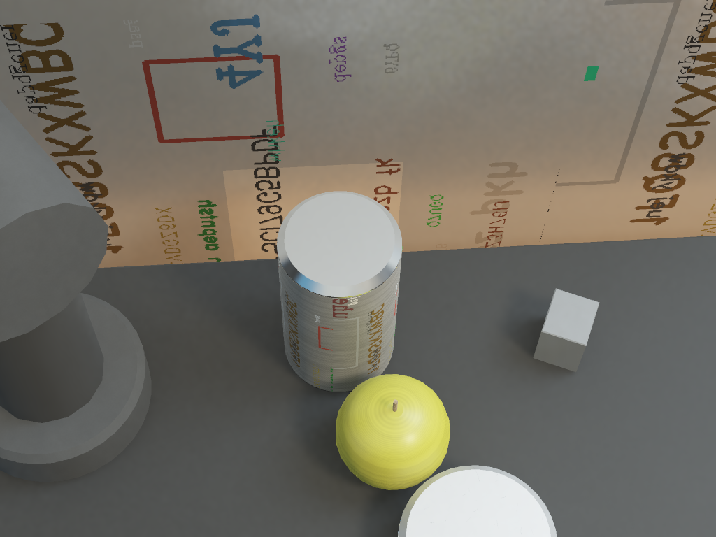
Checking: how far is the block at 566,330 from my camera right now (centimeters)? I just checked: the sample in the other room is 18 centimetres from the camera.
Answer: Around 71.3 centimetres
